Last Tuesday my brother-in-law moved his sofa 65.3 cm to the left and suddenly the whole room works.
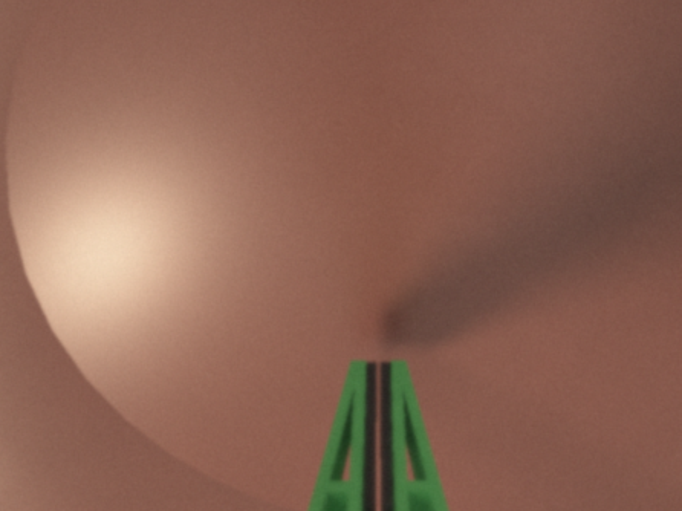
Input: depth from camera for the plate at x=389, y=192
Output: 9.6 cm
